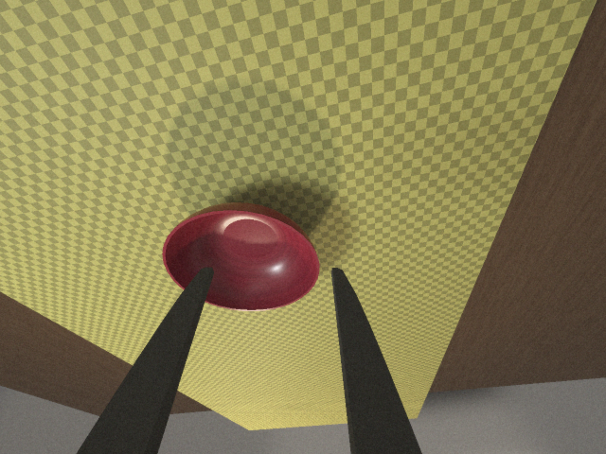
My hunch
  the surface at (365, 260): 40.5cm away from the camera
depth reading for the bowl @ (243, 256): 33.6cm
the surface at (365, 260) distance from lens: 35.3cm
